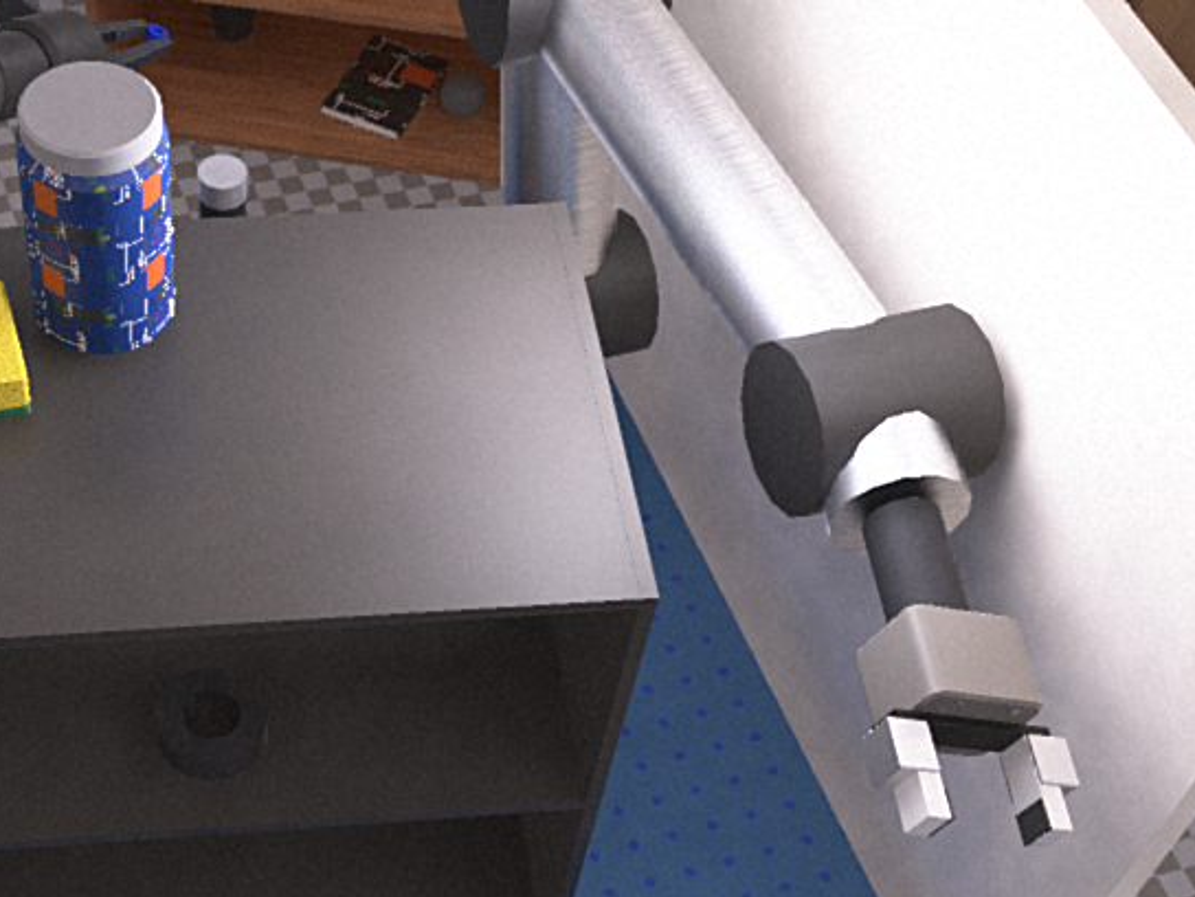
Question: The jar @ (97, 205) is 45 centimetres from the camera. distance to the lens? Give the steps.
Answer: Depth ≈ 45.0 cm (from the question)
Answer: 45.0 cm
